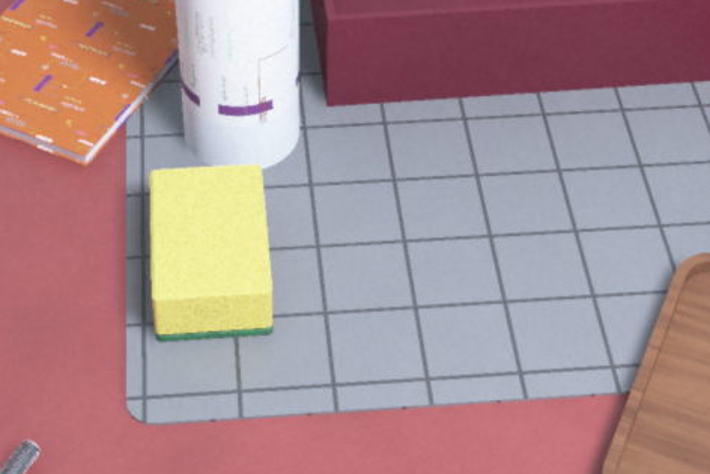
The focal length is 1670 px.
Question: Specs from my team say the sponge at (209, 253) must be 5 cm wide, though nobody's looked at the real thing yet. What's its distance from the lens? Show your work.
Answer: Real span ≈ 6.7 cm
Edge pixels: (151, 256), (266, 249)
Apparent span = sqrt((266 - 151)^2 + (256 - 249)^2) = 115 px
Distance = focal length * real span / apparent span = 1670 * 6.7 / 115 = 97.3 cm
